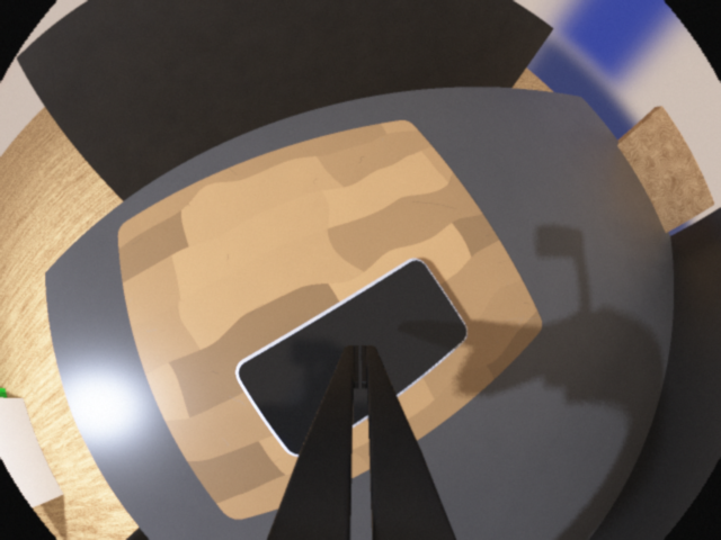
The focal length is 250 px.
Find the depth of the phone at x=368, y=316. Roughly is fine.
0.16 m.
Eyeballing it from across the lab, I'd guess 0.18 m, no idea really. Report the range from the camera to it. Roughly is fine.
0.16 m.
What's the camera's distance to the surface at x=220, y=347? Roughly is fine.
0.14 m.
